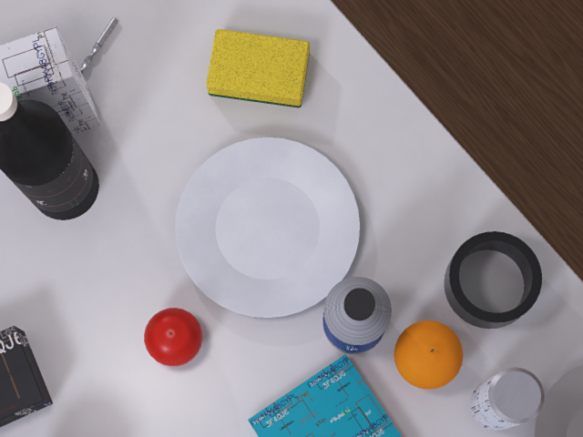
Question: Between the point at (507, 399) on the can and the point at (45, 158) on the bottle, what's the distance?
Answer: 489 mm

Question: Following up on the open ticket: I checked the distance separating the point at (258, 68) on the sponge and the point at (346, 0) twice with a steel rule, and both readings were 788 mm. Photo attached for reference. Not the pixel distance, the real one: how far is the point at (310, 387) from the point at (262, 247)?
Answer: 159 mm

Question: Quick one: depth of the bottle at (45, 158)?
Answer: 1091 mm

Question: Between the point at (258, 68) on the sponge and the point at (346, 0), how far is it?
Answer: 788 mm

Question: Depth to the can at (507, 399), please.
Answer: 1100 mm

